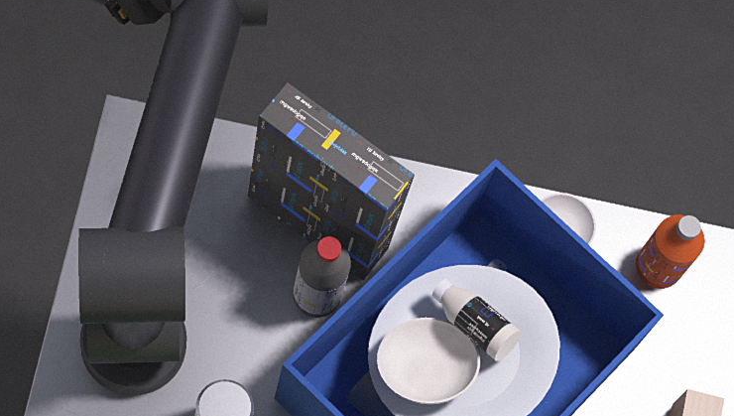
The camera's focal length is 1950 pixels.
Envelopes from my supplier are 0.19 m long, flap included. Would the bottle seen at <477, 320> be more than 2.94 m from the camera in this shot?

no

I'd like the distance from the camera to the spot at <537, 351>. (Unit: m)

2.52

